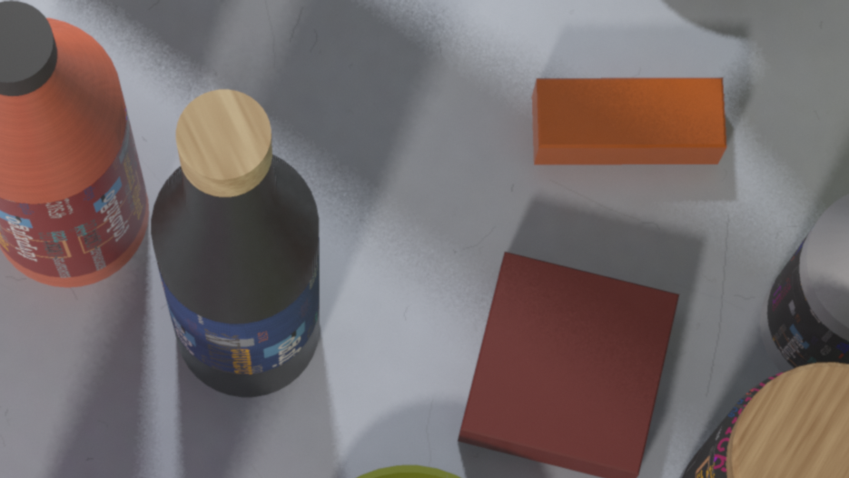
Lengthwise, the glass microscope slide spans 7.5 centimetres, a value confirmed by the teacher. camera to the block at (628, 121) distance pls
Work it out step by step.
True size ~ 8.0 cm
Edge pixels: (532, 121), (725, 120)
Apparent size = sqrt((725 - 532)**2 + (121 - 120)**2) = 193 px
Focal length ~ 2160 px
Distance = focal length * true size / apparent size = 2160 * 8.0 / 193 = 89.5 cm
